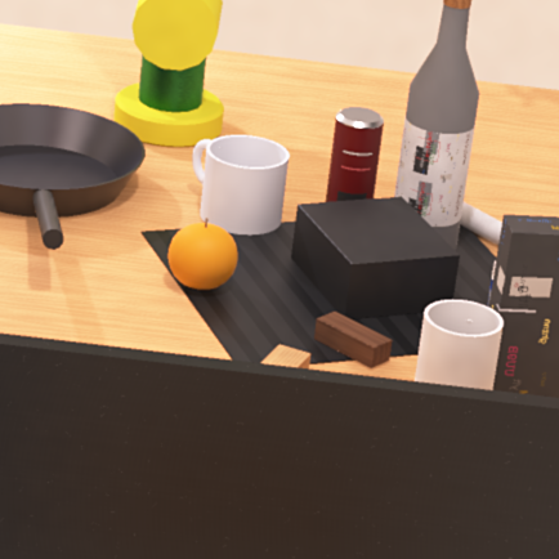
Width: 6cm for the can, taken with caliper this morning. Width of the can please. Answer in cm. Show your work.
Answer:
True size = 6.0 cm (as stated)
No estimate is needed, so the answer is 6.0 cm.
